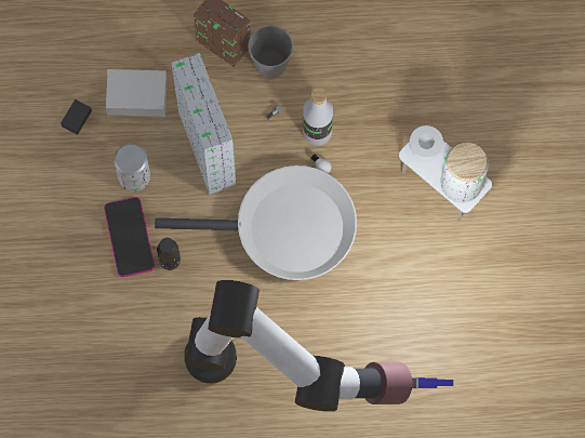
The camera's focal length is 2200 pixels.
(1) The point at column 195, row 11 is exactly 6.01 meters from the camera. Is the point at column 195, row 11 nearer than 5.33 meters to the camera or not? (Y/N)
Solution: N.
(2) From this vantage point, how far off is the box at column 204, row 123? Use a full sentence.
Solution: Measured from the camera, the box at column 204, row 123 is 5.51 meters away.
